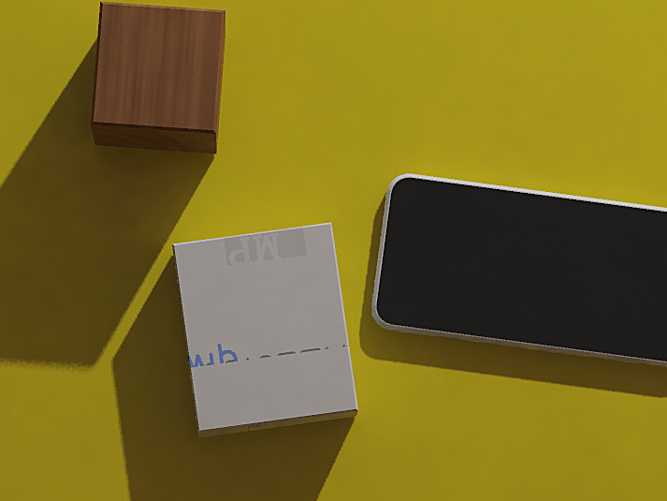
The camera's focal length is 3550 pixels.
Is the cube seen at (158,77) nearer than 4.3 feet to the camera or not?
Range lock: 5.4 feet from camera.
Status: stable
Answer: no
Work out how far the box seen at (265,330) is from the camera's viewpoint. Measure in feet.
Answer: 5.4 feet
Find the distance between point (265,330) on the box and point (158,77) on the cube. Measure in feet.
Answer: 0.4 feet
